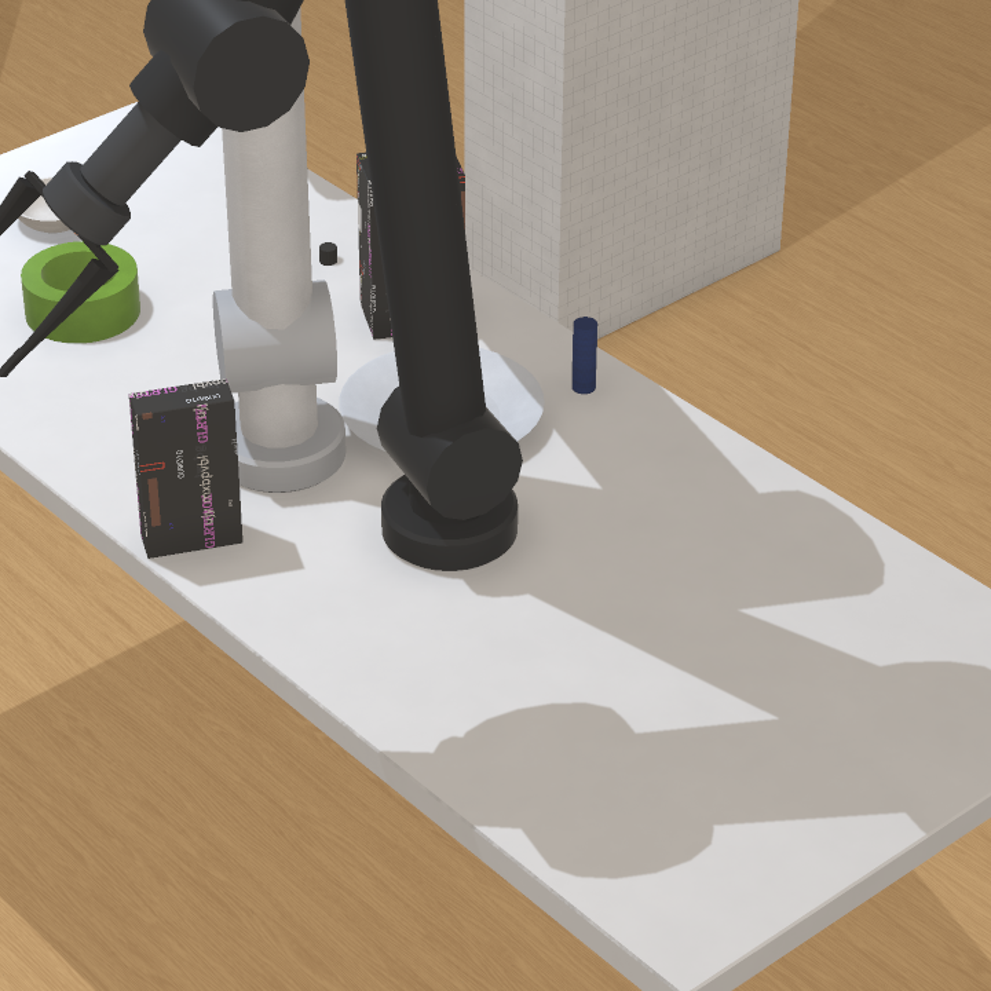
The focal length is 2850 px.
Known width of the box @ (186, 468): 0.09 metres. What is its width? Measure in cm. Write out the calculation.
True size = 9.0 cm (as stated)
No estimate is needed, so the answer is 9.0 cm.
